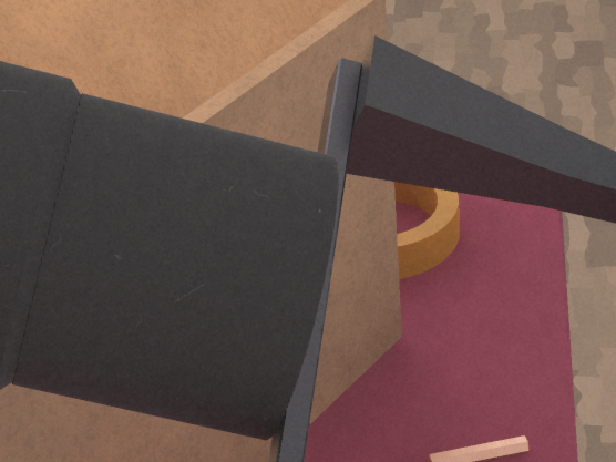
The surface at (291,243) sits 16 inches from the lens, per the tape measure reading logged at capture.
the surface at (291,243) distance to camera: 16 inches.
